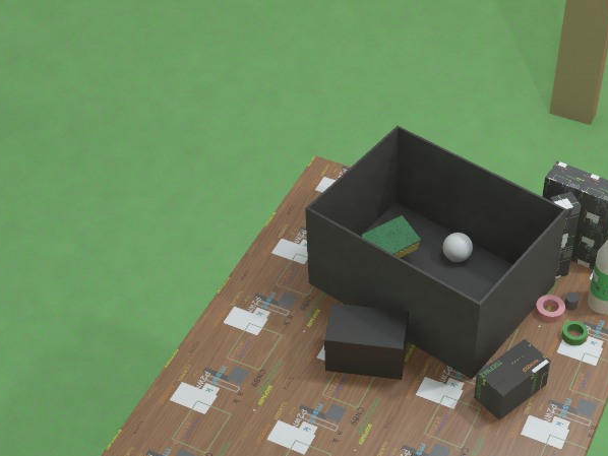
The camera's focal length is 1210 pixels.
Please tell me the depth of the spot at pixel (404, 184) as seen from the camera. 8.4 feet.
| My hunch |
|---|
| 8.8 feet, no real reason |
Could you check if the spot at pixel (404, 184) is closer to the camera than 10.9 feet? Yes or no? Yes.
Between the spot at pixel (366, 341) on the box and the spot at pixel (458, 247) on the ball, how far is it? Estimated: 1.1 feet.
